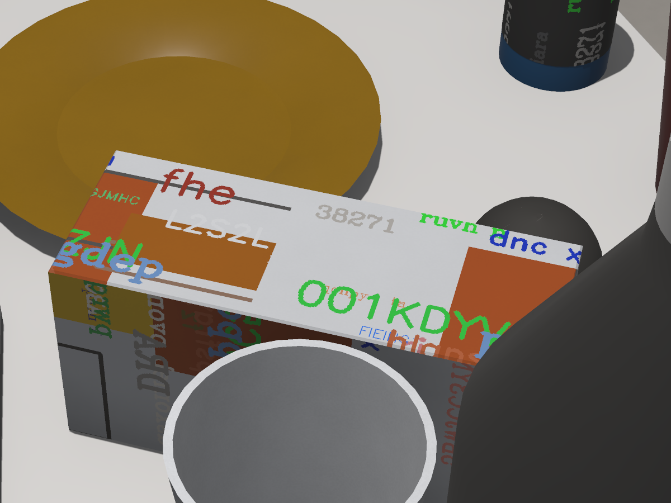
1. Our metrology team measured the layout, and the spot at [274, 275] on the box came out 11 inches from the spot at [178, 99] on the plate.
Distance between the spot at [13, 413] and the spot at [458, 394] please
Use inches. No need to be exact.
9 inches
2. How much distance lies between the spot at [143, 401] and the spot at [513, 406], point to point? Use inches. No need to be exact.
15 inches
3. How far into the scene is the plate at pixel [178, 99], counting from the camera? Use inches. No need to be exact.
38 inches
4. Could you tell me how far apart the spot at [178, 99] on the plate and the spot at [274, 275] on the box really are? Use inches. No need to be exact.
11 inches
